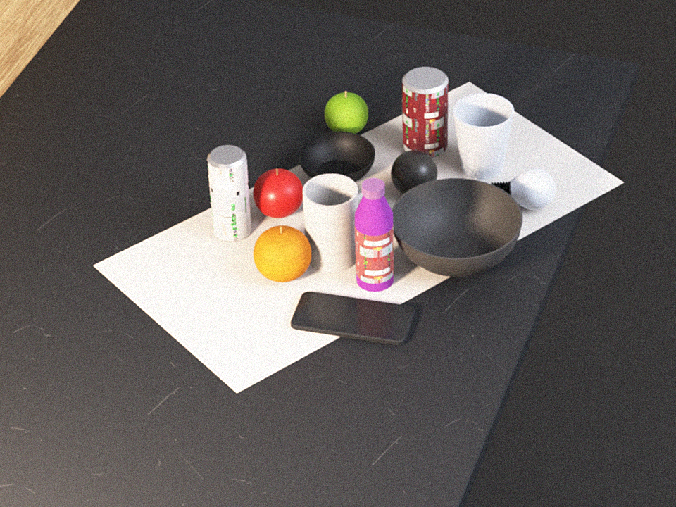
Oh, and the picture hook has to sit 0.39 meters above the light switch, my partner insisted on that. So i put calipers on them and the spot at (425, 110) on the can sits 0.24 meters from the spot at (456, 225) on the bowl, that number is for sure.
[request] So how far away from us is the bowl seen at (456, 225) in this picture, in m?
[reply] 3.64
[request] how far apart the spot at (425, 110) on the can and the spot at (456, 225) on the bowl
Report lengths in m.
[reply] 0.24
